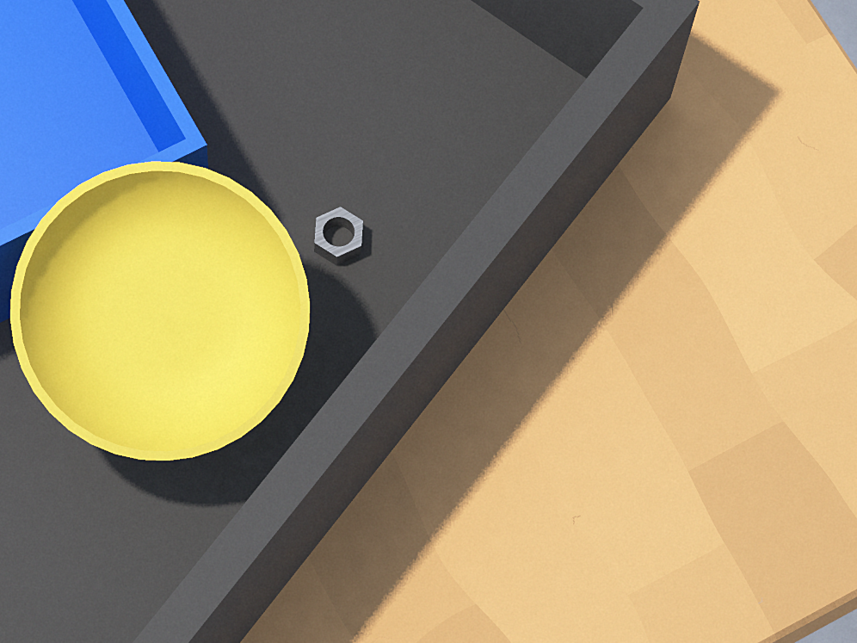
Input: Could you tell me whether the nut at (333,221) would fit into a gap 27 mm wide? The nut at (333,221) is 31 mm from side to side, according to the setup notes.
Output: no
